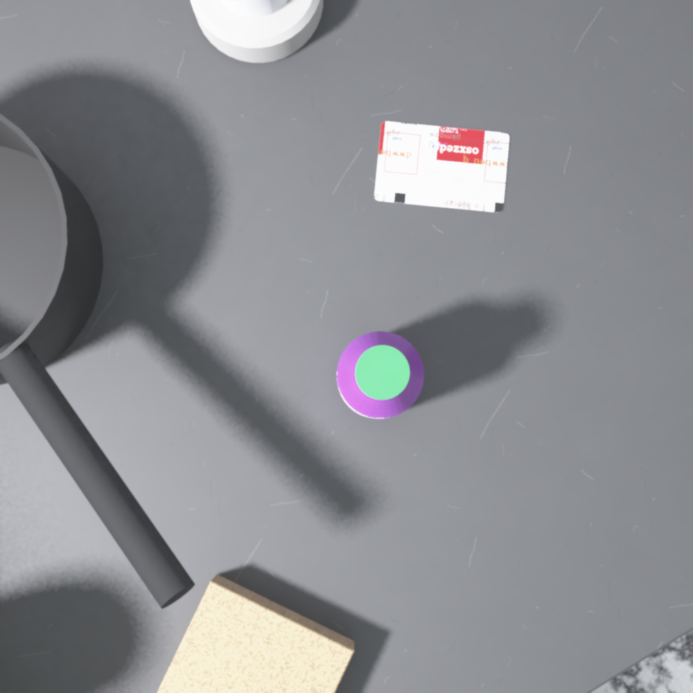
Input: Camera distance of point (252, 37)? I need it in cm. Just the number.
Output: 63.7
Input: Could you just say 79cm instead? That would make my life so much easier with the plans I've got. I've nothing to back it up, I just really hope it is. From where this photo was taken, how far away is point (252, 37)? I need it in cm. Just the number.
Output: 63.7
